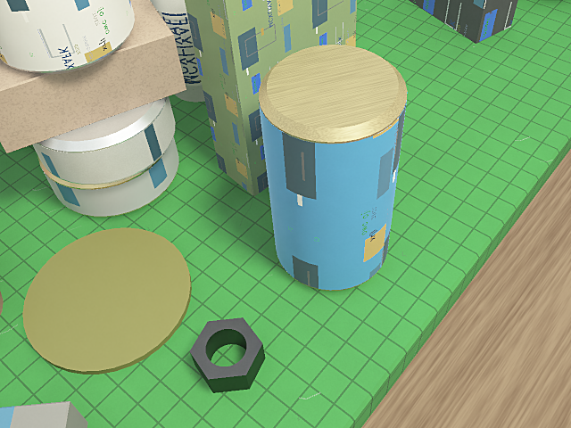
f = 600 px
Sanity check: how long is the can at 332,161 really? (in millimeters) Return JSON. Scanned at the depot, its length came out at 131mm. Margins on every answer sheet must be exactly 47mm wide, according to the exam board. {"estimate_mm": 131}
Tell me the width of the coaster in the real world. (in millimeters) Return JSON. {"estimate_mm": 94}
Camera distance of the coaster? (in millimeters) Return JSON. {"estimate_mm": 337}
